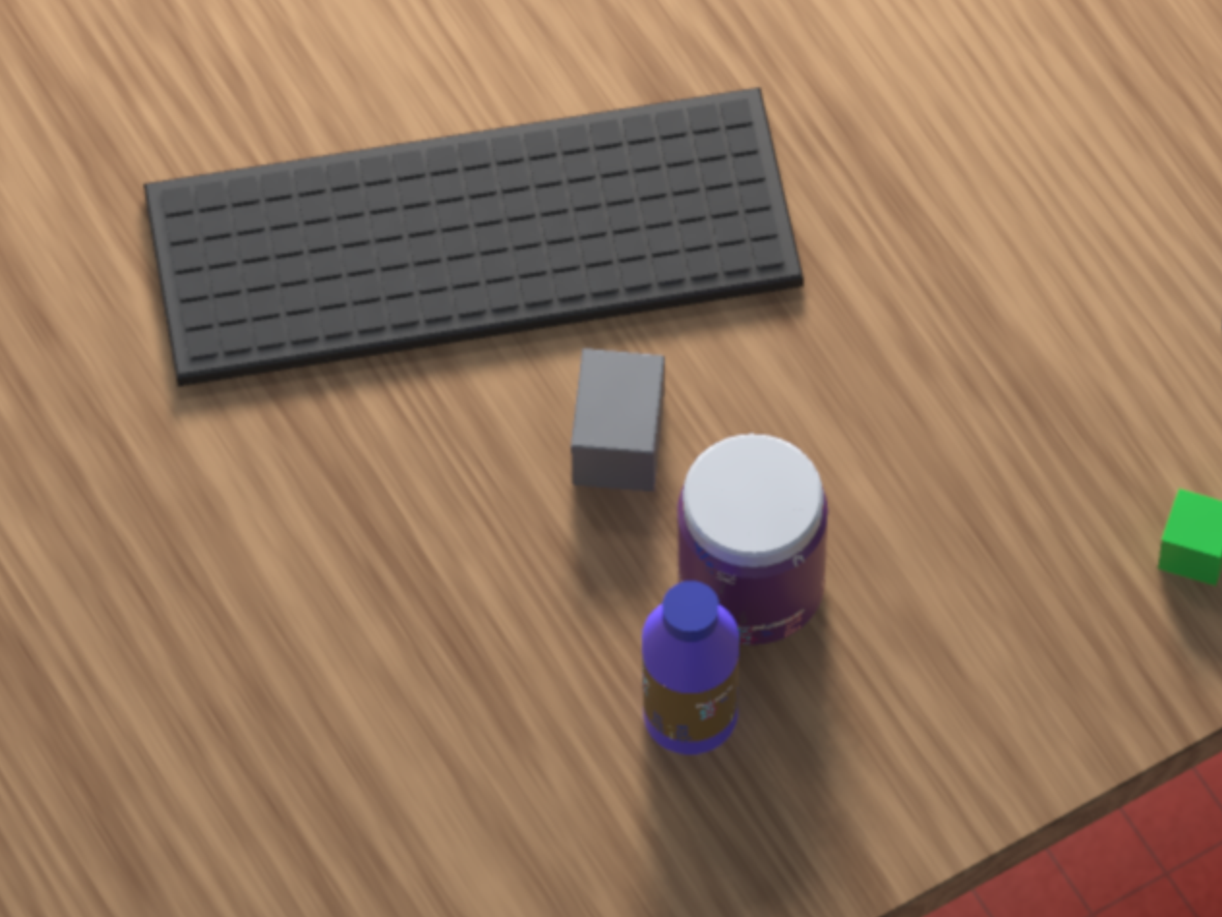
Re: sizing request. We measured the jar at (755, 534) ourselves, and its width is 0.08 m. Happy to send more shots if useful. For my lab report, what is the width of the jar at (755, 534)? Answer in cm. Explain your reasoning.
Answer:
True span = 8.0 cm, as given
No estimate is needed, so the answer is 8.0 cm.
